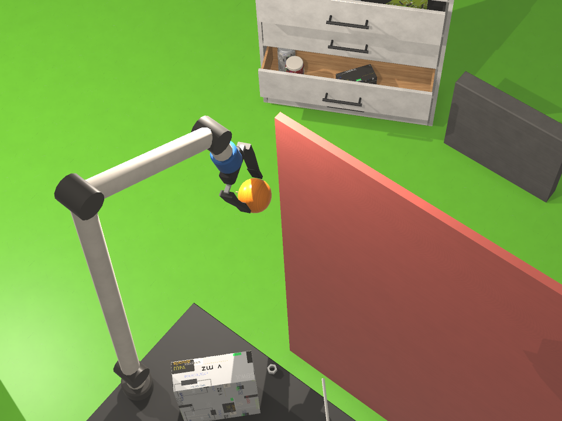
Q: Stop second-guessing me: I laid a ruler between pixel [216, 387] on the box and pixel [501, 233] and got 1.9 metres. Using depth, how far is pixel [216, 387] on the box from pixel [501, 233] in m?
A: From pixel [216, 387] on the box to pixel [501, 233] it is 1.9 metres.
